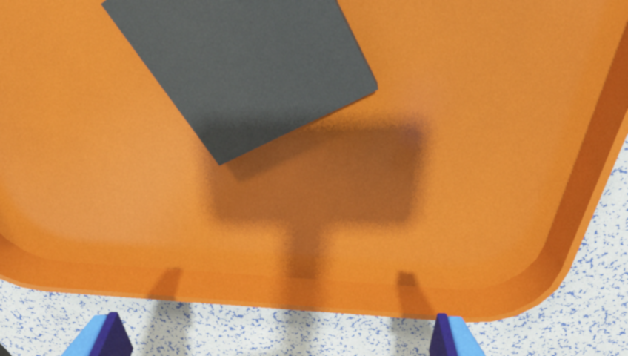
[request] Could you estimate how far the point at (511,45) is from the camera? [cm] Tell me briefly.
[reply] 12 cm or so.
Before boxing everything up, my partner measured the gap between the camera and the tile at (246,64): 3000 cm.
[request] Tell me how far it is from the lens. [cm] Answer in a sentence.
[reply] 3000 cm can't be right. It looks like about 12 cm.
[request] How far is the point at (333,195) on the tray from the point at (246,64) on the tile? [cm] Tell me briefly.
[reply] Approximately 5 cm.
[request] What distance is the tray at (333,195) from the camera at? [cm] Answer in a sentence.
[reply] That's 14 cm.
